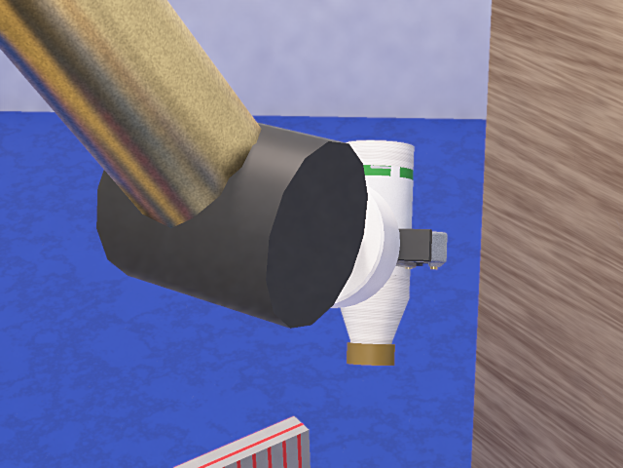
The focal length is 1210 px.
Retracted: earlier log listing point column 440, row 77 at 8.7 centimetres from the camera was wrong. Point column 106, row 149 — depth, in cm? 43.3 centimetres
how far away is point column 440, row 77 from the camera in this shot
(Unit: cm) 374.7 centimetres
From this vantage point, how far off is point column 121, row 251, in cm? 47.9 centimetres
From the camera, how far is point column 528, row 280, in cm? 178.5 centimetres
